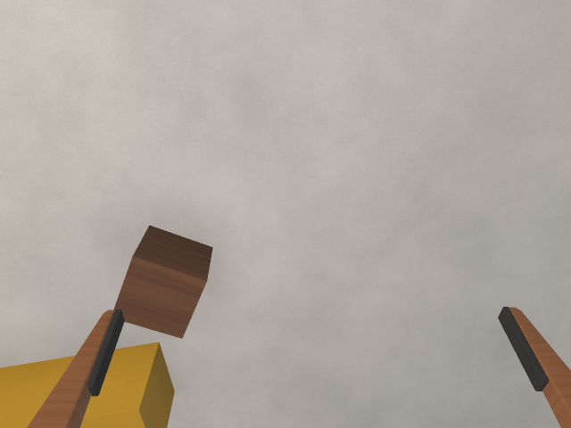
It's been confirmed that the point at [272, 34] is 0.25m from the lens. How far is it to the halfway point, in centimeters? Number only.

12.5

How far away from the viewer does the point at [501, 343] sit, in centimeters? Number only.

35.3

